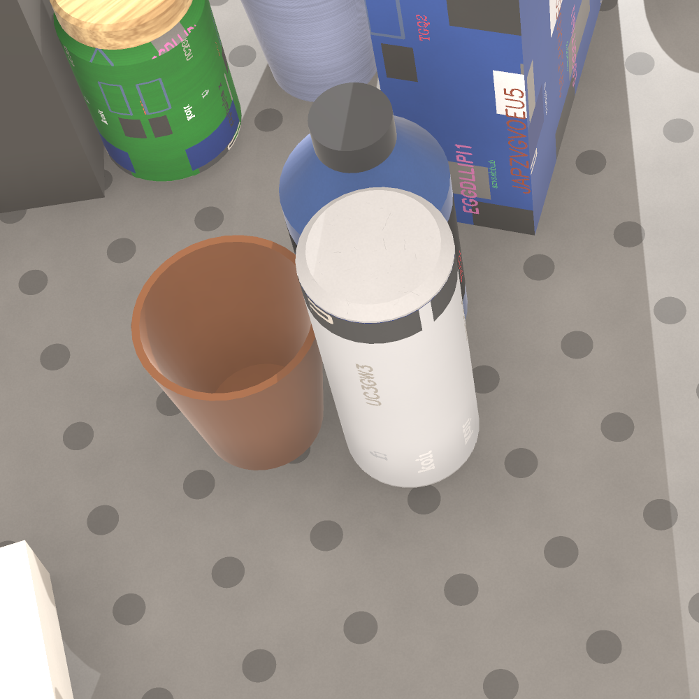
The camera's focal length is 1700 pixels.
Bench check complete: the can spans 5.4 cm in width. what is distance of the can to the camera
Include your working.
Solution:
Actual size ≈ 5.4 cm (as stated)
Endpoints: (318, 348), (465, 327)
Size in the image = sqrt((465 - 318)^2 + (348 - 327)^2) = 148 px
Depth = focal length * actual size / size in the image = 1700 * 5.4 / 148 = 62.0 cm
